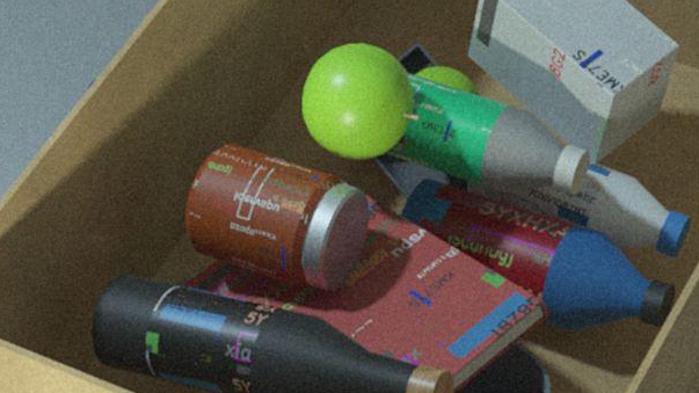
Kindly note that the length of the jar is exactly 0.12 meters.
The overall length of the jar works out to 0.12 meters.
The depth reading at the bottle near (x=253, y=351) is 1.61 meters.
